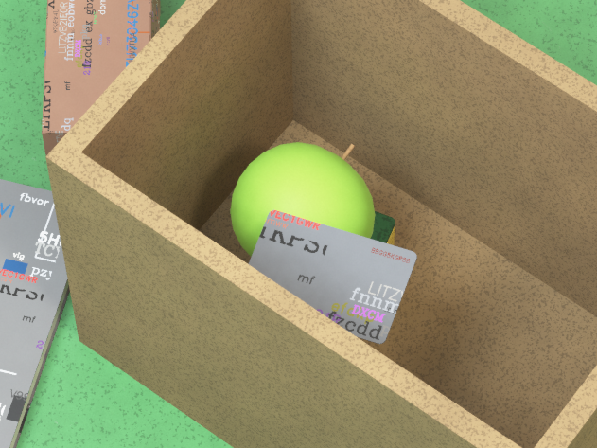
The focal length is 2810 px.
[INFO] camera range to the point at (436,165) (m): 1.59
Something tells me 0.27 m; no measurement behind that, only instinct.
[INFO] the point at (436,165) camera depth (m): 1.59
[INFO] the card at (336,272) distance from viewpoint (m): 1.5
